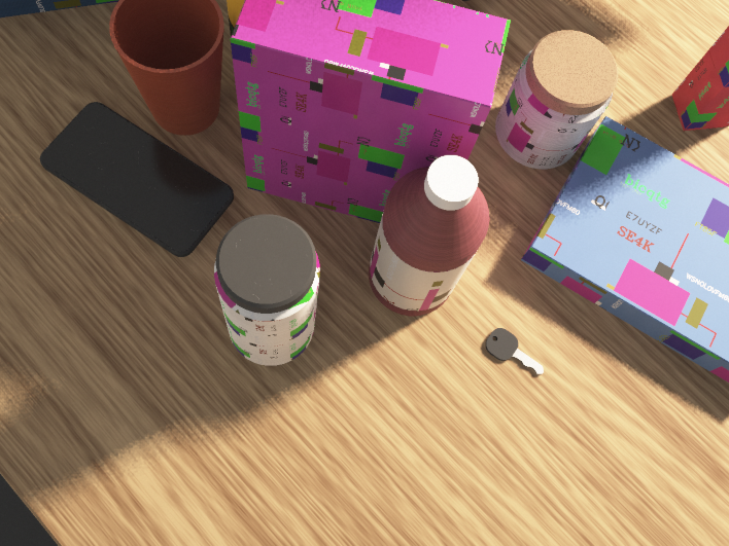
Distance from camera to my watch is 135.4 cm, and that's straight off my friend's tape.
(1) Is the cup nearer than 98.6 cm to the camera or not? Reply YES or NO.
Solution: YES
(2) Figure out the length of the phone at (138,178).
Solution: Around 14.5 cm
